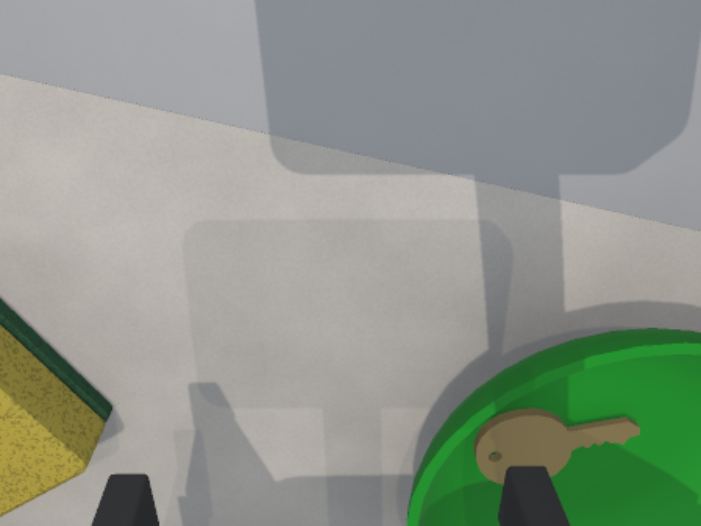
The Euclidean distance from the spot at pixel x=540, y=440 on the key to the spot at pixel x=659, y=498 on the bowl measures 5 cm.
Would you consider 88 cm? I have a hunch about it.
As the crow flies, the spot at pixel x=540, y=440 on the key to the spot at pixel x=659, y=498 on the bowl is 5 cm.
